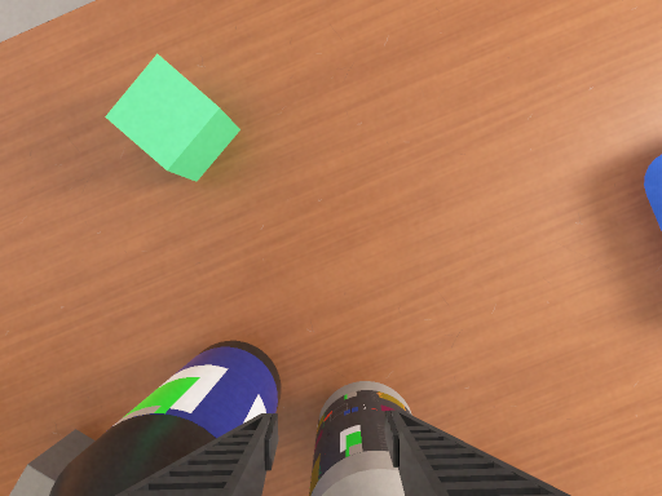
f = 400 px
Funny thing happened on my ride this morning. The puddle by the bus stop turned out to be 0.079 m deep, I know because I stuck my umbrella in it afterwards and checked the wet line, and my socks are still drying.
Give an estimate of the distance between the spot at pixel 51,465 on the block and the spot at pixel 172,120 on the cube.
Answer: about 0.207 m
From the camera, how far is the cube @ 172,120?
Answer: about 0.208 m
